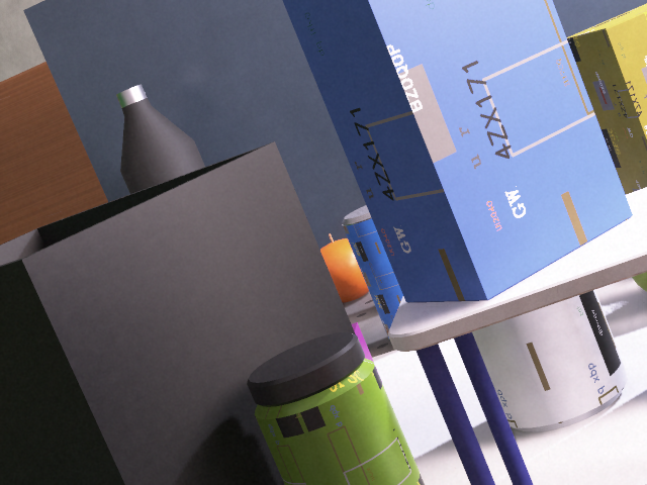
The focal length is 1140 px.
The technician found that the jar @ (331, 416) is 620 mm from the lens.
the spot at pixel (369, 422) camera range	629 mm
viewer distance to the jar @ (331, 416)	620 mm
